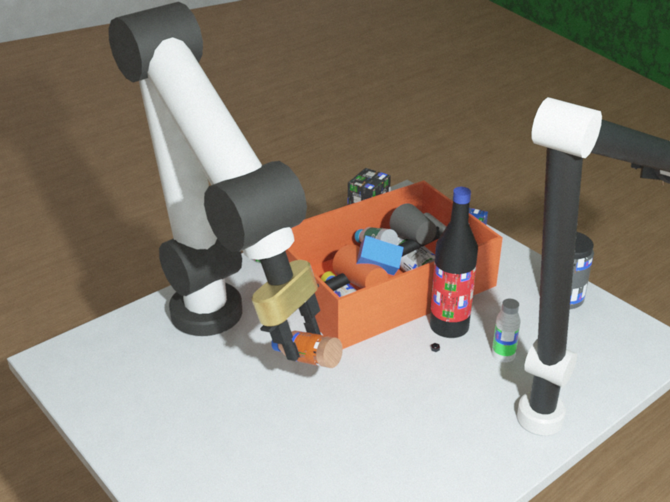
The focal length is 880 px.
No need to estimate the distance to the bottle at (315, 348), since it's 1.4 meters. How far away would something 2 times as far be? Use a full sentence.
That comes to 2.8 meters.
